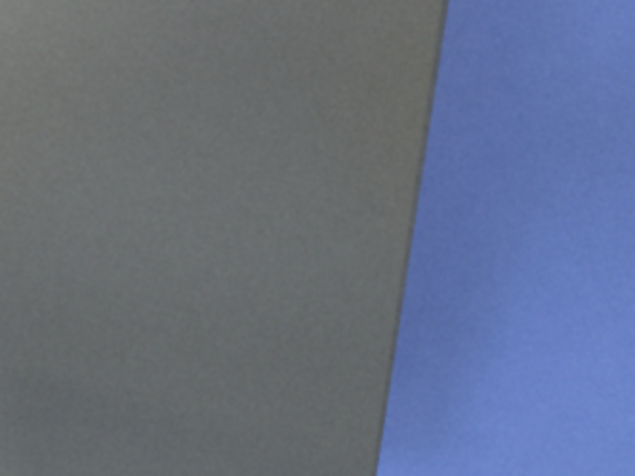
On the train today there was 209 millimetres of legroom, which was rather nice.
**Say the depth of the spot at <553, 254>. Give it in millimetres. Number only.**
202

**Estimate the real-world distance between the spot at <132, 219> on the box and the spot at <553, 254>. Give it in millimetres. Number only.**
112

